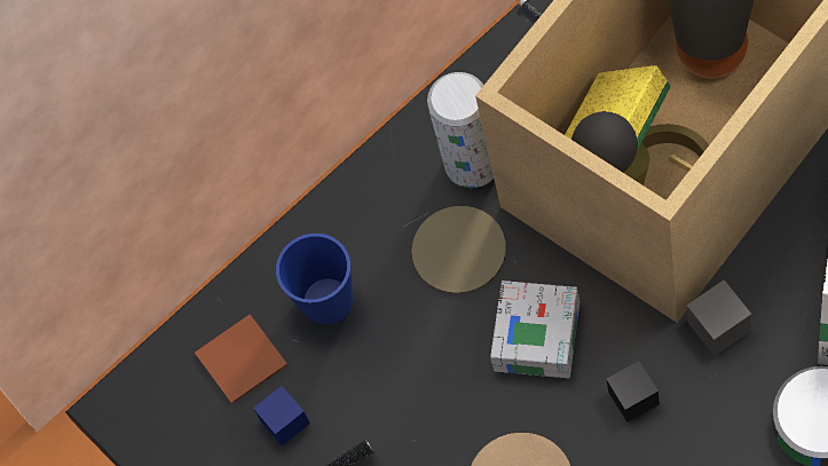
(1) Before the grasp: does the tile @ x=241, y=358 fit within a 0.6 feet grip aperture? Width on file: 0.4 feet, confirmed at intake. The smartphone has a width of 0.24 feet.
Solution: yes
